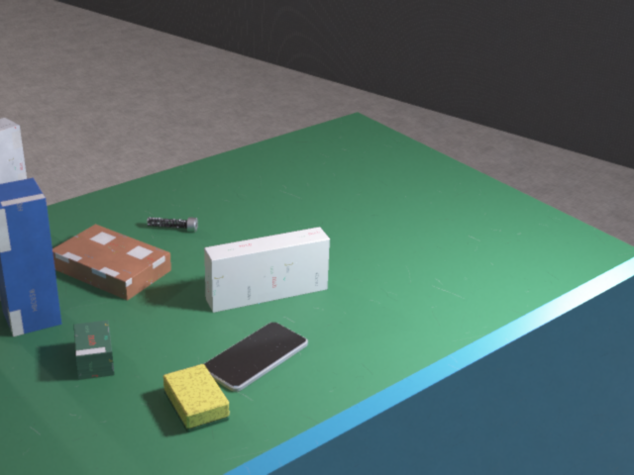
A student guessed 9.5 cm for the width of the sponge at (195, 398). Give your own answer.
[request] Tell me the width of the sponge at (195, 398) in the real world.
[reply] 6.2 cm
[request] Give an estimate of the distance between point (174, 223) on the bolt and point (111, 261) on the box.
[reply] 17.5 cm
